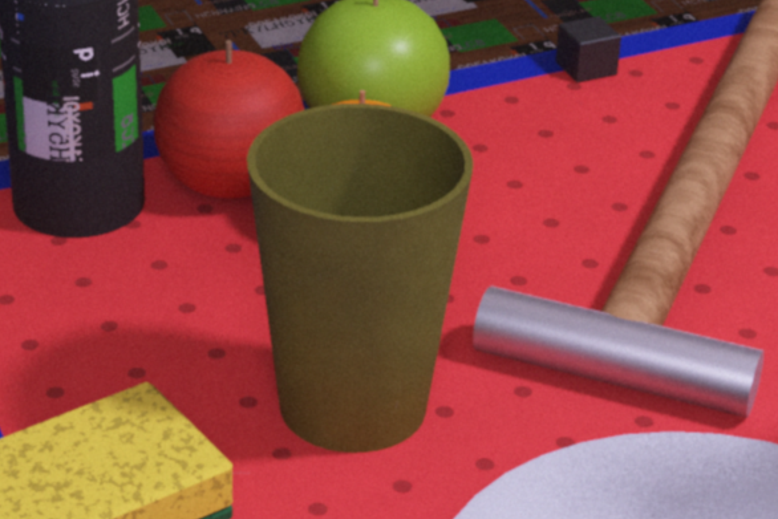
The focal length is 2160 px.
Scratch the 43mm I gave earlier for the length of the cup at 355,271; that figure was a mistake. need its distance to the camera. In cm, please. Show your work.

True span ≈ 13.1 cm
Endpoints: (306, 441), (371, 104)
Span in pixels = √((371 - 306)² + (441 - 104)²) = 343 px
Depth = focal length · true span / span in pixels = 2160 · 13.1 / 343 = 82.5 cm
